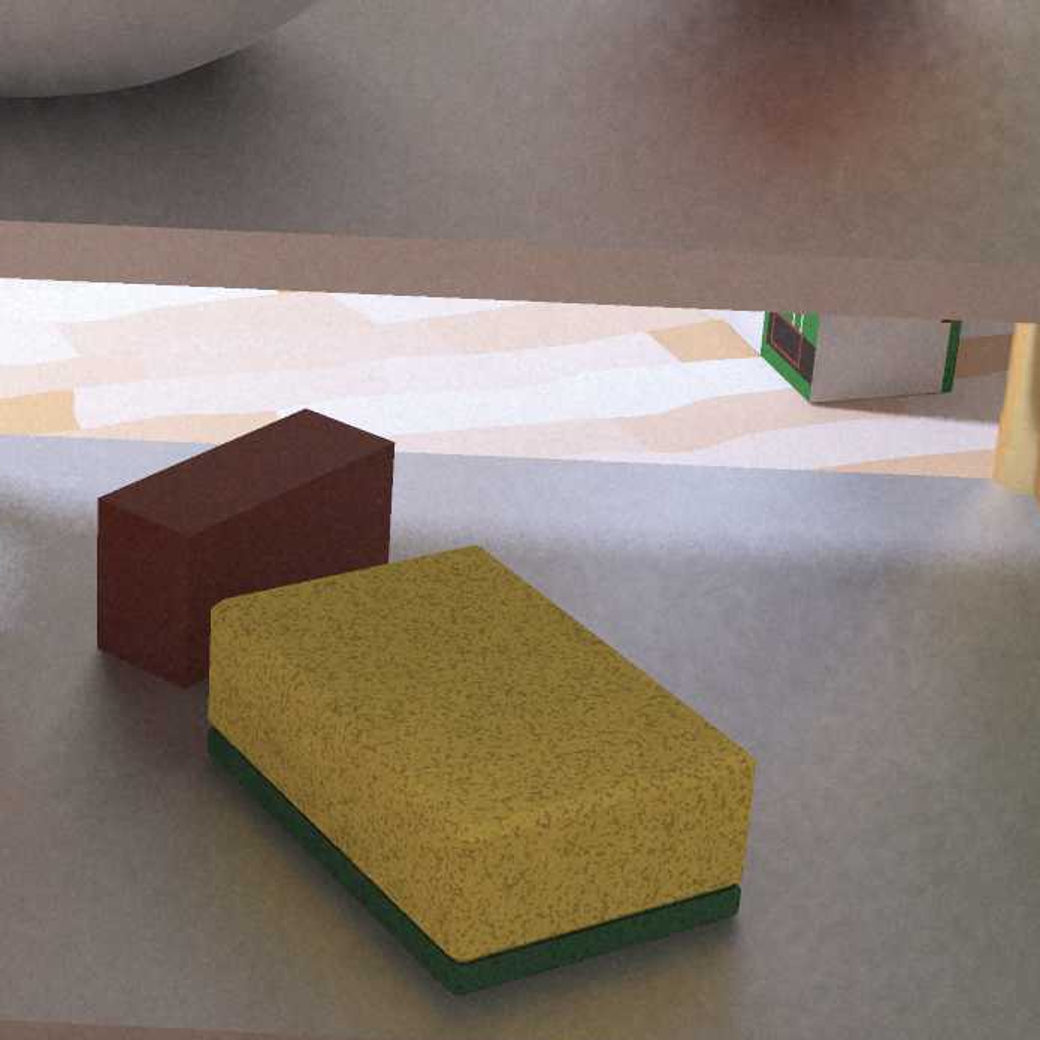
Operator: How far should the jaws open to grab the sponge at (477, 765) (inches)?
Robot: 2.7 inches.
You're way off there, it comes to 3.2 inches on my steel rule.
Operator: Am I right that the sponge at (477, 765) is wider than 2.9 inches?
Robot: Yes.
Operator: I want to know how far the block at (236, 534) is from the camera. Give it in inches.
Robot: 29.1 inches.
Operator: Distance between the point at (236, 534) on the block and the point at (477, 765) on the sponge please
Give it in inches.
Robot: 4.9 inches.
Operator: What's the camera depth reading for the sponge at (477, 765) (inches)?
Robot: 25 inches.
